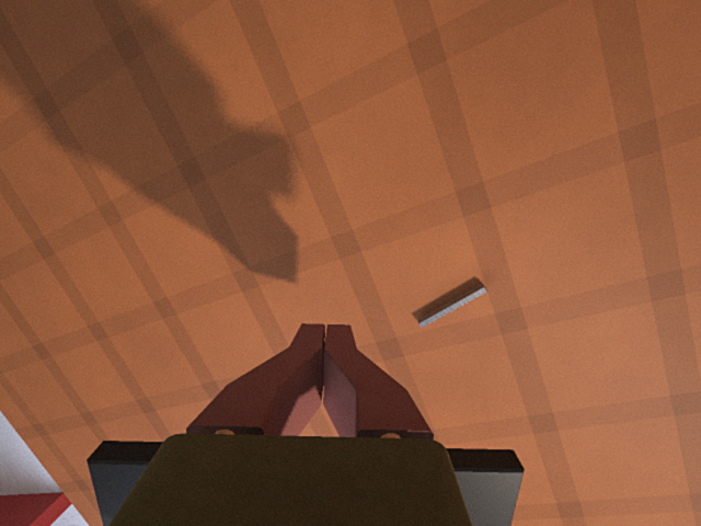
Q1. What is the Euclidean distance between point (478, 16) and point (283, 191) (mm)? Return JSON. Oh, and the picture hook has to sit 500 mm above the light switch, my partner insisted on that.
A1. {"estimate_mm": 96}

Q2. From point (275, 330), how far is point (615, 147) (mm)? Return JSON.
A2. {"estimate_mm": 162}

